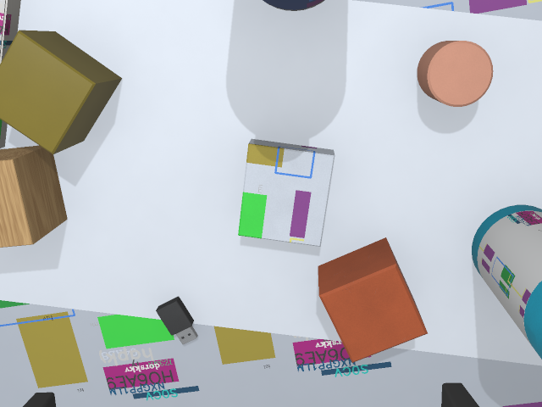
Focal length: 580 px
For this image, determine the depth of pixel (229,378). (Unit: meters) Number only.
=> 0.45
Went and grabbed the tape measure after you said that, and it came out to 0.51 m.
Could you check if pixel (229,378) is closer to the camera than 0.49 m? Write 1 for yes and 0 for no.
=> 0
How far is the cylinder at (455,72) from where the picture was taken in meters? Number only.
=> 0.39
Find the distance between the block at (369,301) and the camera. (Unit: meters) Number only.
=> 0.42
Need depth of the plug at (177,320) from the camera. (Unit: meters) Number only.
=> 0.49
